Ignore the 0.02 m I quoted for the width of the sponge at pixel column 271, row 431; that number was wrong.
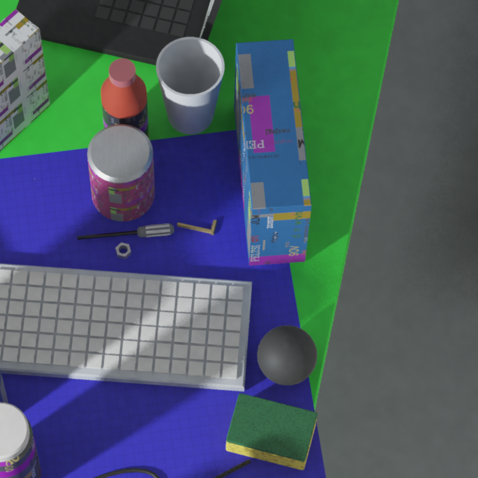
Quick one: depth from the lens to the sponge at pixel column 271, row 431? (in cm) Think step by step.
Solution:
Physical span ~ 9.0 cm
Edge pixels: (231, 421), (311, 441)
Span in pixels = sqrt((311 - 231)**2 + (441 - 421)**2) = 82 px
Focal length ~ 2040 px
Distance from the camera = focal length * physical span / span in pixels = 2040 * 9.0 / 82 = 223.9 cm
